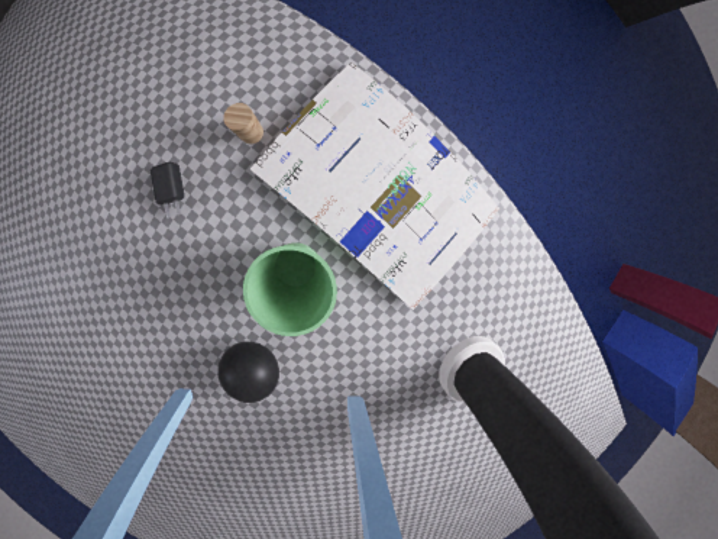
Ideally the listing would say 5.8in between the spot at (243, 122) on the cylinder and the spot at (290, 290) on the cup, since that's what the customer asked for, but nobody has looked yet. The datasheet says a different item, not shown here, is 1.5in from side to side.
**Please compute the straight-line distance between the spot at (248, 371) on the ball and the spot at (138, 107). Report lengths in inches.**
12.4

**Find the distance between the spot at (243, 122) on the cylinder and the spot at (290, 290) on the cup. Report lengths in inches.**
6.5

